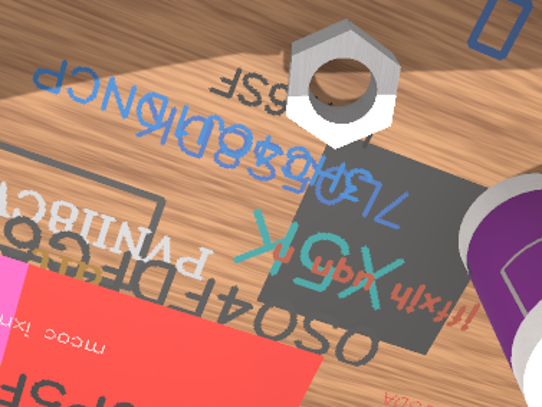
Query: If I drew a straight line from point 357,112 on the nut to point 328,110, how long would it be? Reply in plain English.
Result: Somewhere around 12 millimeters.
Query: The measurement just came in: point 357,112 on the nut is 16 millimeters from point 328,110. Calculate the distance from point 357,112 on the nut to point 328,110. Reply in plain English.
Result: It comes to 16 millimeters.
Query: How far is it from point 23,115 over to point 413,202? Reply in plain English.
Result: I get 209 millimeters.
